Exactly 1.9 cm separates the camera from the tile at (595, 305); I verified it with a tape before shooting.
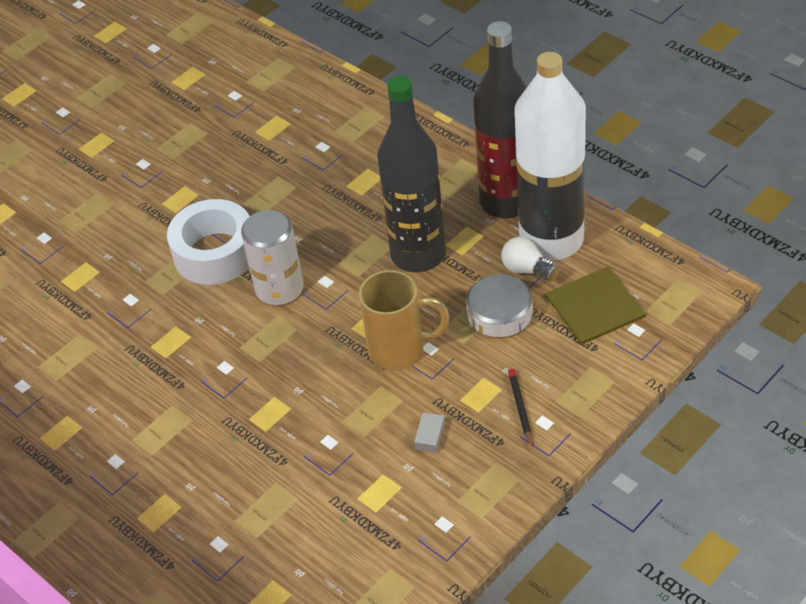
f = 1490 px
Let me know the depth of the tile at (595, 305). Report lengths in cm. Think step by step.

1.9 cm can't be right, so I'll go by the picture.
True span: about 9.7 cm
Endpoints: (562, 319), (627, 290)
Span in the image = sqrt((627 - 562)^2 + (319 - 290)^2) = 71 px
Depth = focal length * true span / span in the image = 1490 * 9.7 / 71 = 203.6 cm
